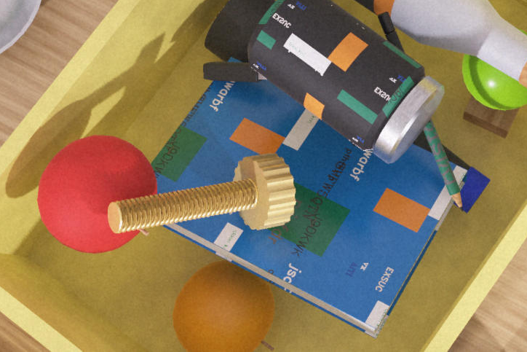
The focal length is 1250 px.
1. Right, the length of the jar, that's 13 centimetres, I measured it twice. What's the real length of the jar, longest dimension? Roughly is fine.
13 centimetres
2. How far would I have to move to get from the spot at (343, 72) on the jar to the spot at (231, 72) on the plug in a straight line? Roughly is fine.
13 centimetres
